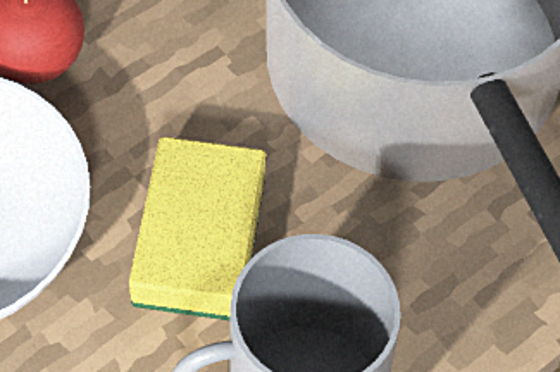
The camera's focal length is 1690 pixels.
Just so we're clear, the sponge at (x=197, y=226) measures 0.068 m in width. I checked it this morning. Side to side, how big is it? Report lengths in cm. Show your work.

Physical size: about 6.8 cm (as stated)
There's nothing to calculate: the width is 6.8 cm.
